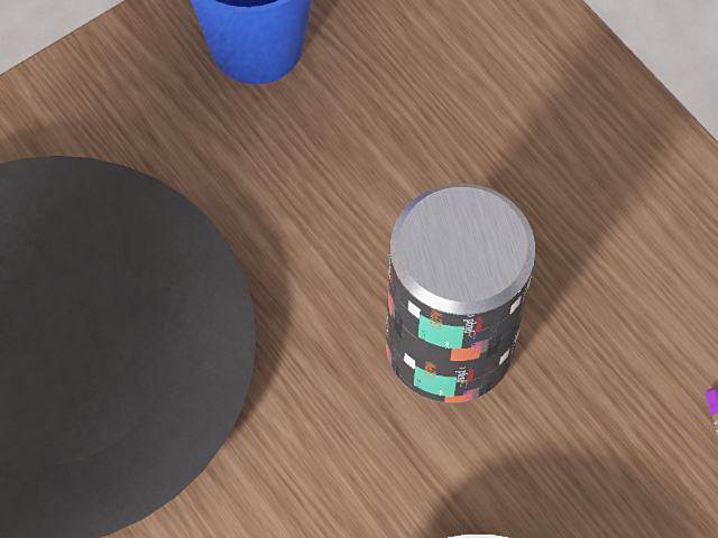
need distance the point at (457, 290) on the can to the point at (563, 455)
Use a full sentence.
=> From the point at (457, 290) on the can to the point at (563, 455) it is 140 millimetres.
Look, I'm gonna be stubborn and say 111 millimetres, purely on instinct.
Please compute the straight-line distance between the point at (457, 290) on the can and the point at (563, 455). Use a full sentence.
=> The segment joining the point at (457, 290) on the can and the point at (563, 455) has a length of 140 millimetres.
